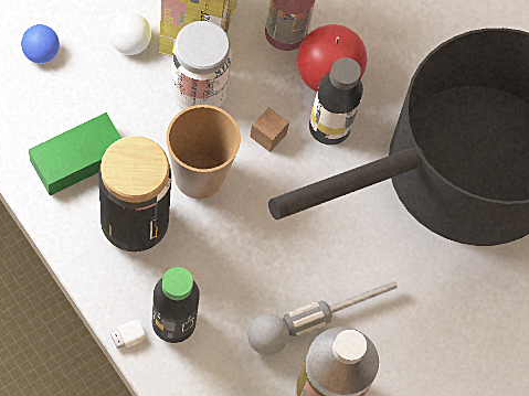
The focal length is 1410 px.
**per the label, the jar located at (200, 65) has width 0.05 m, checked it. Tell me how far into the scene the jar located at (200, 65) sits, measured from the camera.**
~1.24 m

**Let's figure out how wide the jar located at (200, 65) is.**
0.05 m

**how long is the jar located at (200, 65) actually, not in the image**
~0.07 m

